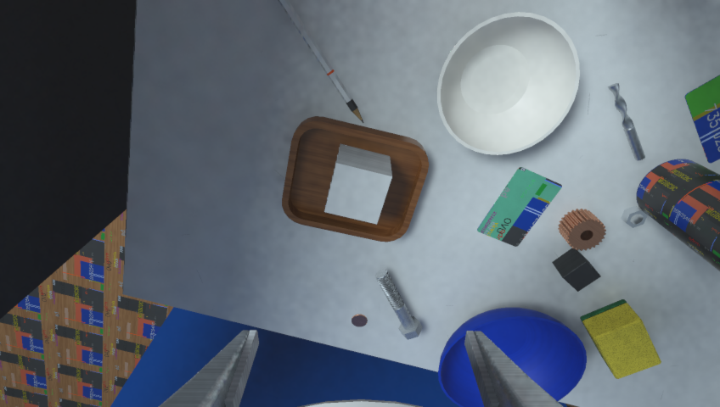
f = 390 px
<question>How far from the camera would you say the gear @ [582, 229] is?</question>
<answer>roughly 41.5 centimeters</answer>
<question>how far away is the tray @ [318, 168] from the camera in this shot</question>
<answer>roughly 41.2 centimeters</answer>
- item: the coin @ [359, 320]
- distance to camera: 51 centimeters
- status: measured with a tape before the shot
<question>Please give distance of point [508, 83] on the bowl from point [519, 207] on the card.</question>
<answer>roughly 13.6 centimeters</answer>
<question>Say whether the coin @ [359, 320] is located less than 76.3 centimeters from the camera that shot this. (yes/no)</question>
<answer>yes</answer>
